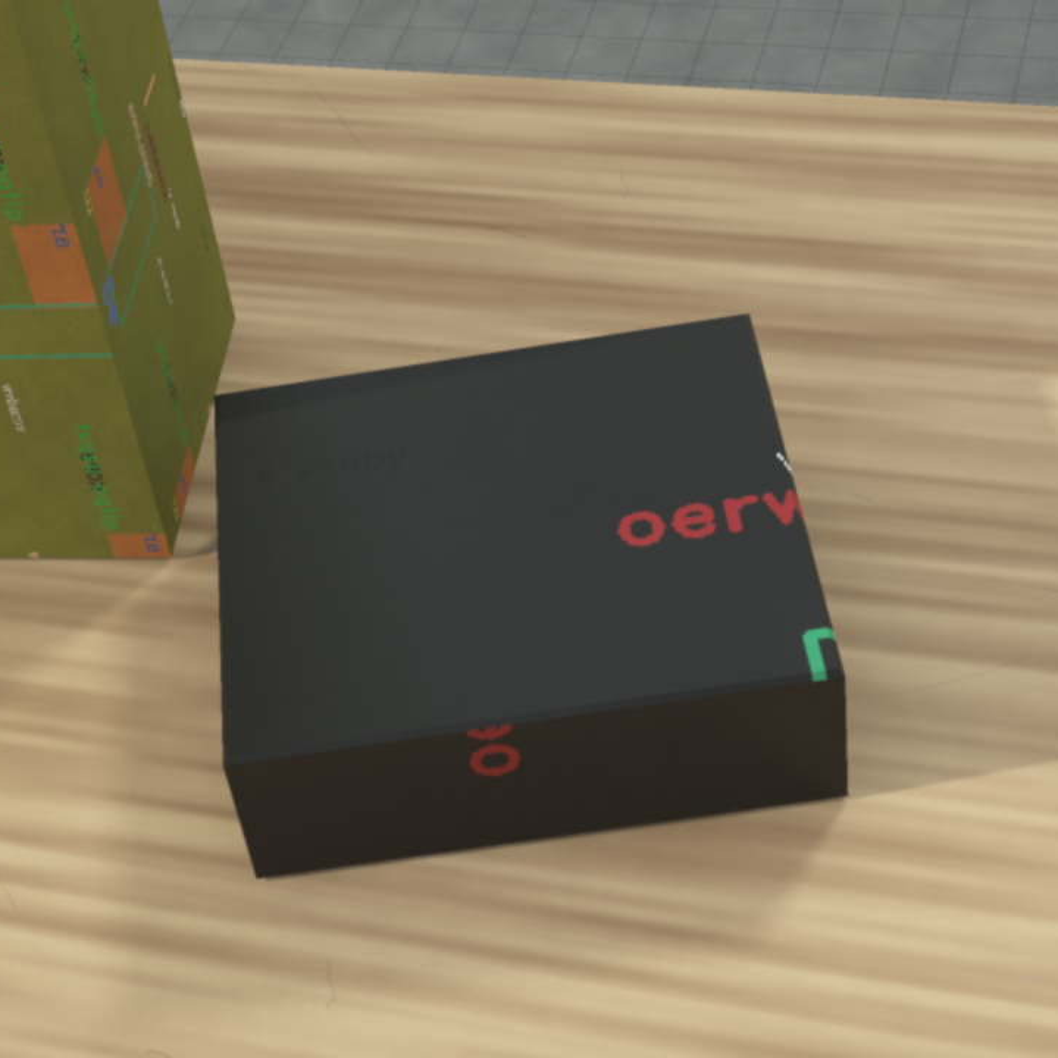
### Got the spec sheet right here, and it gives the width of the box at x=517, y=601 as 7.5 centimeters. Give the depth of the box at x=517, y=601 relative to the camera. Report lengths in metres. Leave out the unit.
0.315

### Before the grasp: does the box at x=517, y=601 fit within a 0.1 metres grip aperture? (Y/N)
Y.

